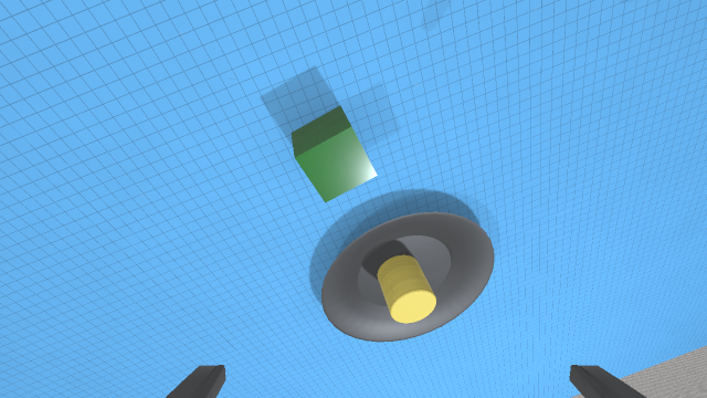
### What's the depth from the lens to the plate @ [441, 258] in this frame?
around 328 mm

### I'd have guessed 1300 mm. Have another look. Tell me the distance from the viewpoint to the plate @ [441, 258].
around 328 mm

